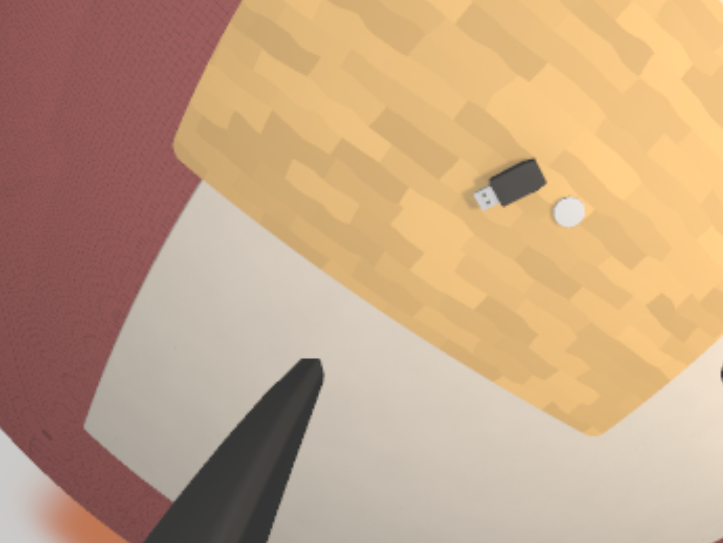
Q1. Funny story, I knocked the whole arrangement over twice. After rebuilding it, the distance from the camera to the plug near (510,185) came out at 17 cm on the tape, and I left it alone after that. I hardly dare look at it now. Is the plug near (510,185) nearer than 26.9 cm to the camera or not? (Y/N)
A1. Y

